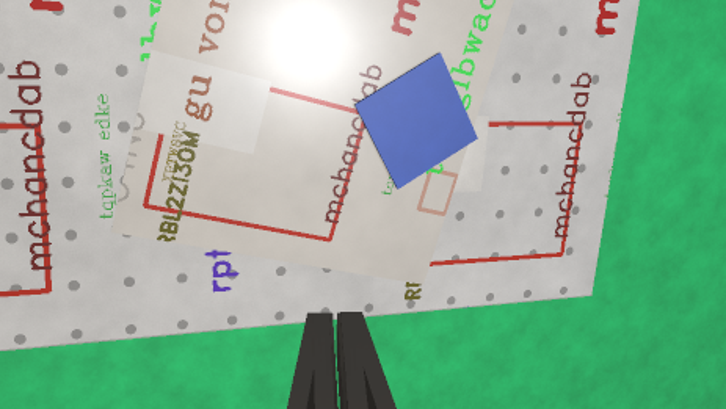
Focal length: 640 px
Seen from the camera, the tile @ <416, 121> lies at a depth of 0.444m.
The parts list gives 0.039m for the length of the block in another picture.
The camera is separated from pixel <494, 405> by 1.481m.
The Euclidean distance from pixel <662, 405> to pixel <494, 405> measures 0.488m.
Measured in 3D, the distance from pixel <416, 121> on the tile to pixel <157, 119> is 0.172m.
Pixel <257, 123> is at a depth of 0.407m.
